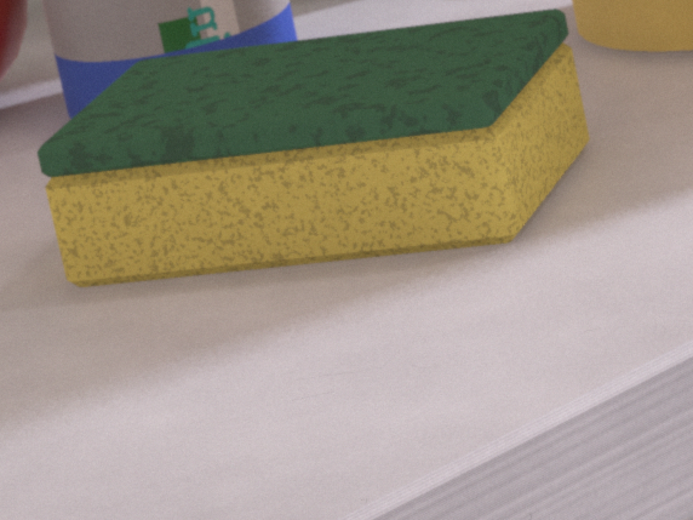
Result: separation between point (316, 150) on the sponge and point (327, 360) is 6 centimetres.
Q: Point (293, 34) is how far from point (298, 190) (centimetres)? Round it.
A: 15 centimetres
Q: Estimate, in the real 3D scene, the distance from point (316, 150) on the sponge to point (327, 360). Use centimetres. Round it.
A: 6 centimetres
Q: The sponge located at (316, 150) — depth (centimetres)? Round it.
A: 77 centimetres
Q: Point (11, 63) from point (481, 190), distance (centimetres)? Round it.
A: 20 centimetres
